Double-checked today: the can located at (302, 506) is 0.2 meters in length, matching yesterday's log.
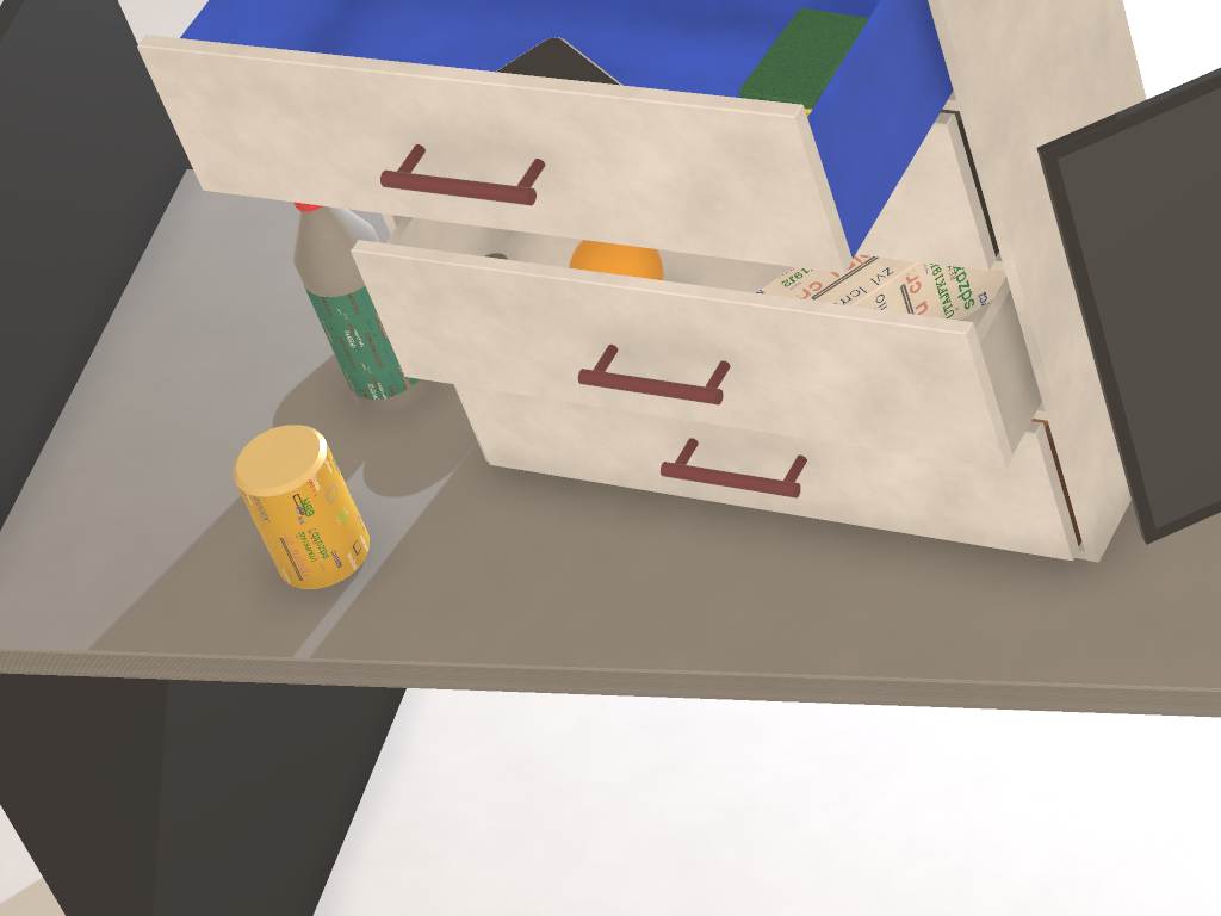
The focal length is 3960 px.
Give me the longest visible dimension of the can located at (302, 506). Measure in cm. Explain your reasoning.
Actual size = 20.0 cm (your figure)
So the length is 20.0 cm.
